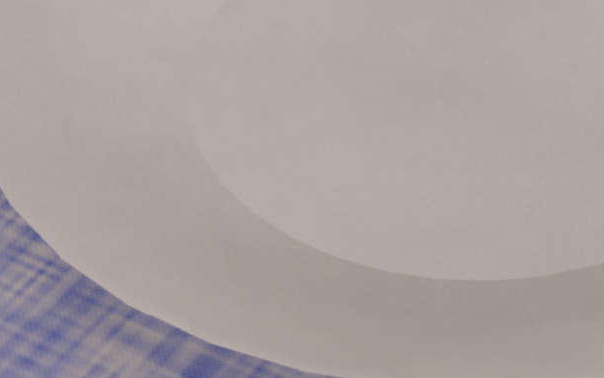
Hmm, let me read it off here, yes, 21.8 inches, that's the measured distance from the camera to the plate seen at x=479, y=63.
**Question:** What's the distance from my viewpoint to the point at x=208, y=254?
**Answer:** 19.9 inches

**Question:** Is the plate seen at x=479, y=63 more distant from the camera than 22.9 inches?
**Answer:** no

